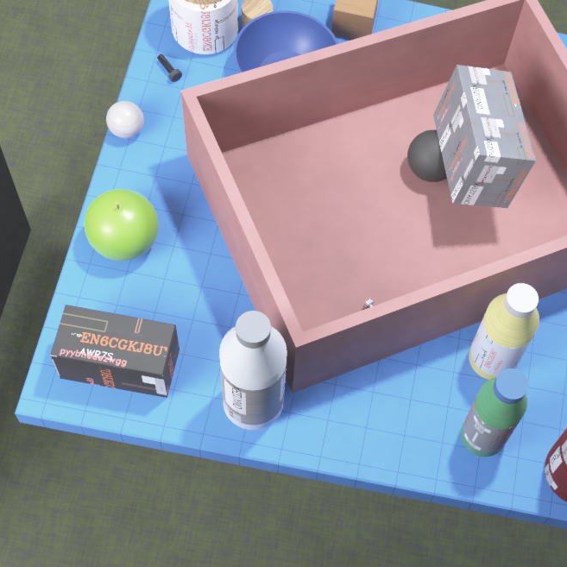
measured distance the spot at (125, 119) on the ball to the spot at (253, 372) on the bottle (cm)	37.3
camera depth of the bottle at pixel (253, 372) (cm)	102.5
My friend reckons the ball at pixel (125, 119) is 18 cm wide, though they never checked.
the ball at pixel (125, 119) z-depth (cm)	123.4
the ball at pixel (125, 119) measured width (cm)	3.9
